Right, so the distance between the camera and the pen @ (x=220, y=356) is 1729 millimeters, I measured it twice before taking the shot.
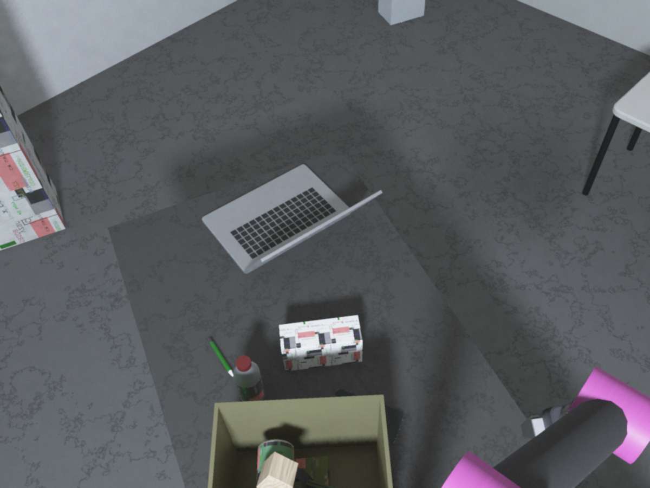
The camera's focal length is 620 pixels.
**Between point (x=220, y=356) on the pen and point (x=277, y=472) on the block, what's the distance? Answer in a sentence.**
It comes to 521 millimeters.

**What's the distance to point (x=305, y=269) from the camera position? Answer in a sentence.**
It's 1920 millimeters away.

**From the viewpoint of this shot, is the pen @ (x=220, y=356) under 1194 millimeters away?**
No.

